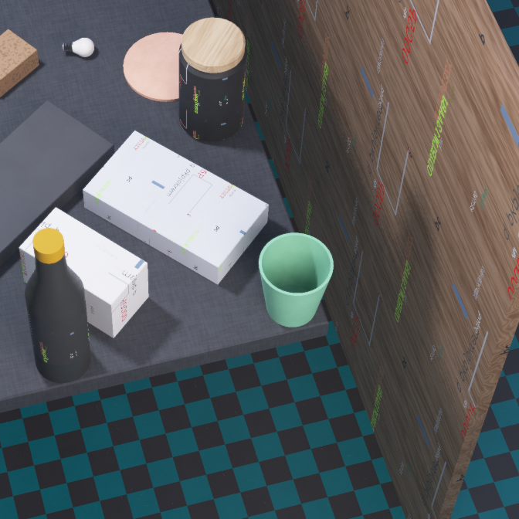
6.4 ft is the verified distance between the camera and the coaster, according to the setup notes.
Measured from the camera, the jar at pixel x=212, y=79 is 5.9 ft away.
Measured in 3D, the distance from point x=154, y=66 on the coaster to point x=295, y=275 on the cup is 1.1 ft.
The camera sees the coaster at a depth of 6.4 ft.
